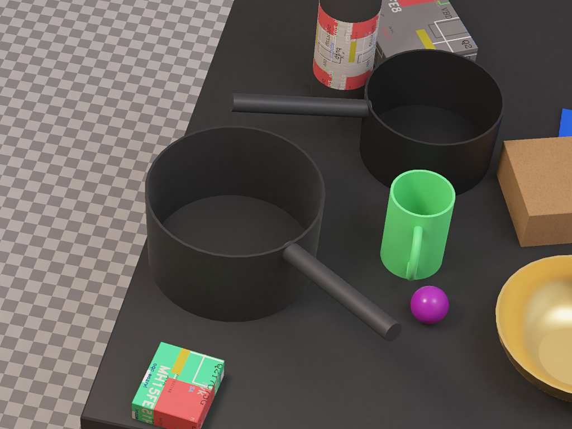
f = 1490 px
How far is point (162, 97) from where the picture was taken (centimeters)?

294 cm

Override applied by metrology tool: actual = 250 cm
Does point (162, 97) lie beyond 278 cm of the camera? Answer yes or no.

no

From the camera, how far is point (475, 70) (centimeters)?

157 cm

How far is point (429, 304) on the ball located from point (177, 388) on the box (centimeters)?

25 cm

